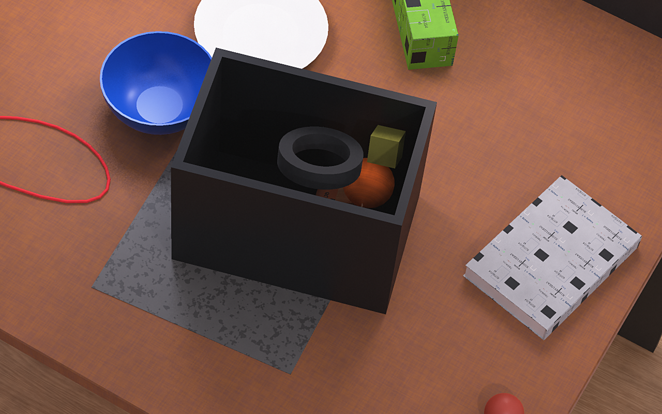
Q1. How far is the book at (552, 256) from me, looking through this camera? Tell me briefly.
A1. About 8.5 feet from the camera.

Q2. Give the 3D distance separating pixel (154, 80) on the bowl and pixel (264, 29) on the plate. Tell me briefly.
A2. Approximately 0.6 feet.

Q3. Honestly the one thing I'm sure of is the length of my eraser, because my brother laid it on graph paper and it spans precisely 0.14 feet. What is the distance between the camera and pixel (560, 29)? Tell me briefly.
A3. The camera is 9.3 feet from pixel (560, 29).

